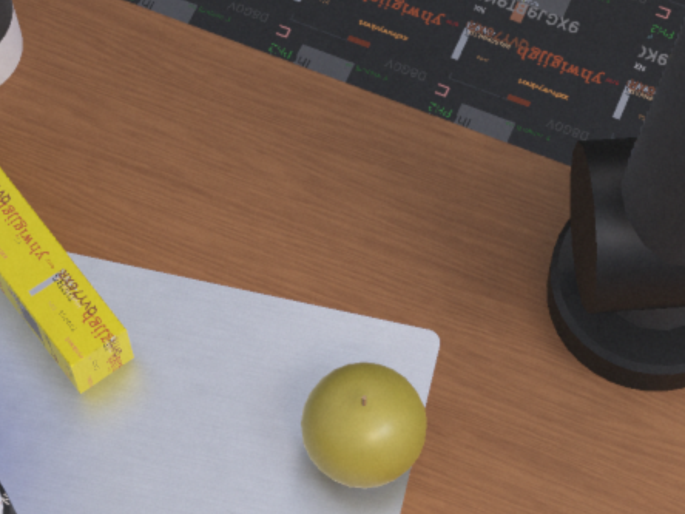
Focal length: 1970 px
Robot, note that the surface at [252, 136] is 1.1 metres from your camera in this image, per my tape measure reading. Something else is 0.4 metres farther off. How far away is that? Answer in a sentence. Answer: That would be 1.5 metres.
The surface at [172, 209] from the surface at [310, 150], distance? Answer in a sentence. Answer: I get 0.084 metres.
